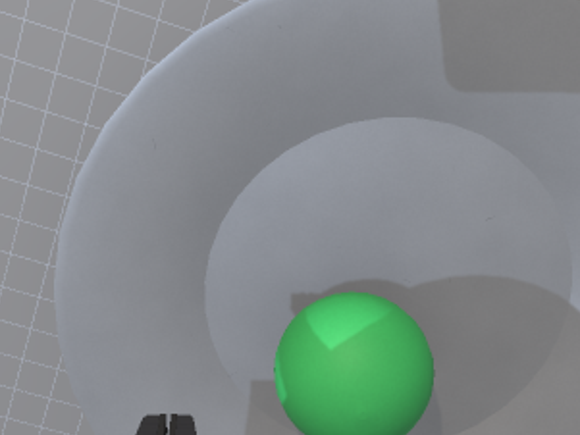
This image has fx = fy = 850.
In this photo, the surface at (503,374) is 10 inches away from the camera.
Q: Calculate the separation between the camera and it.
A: 10 inches
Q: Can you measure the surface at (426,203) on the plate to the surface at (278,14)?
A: 2.6 inches
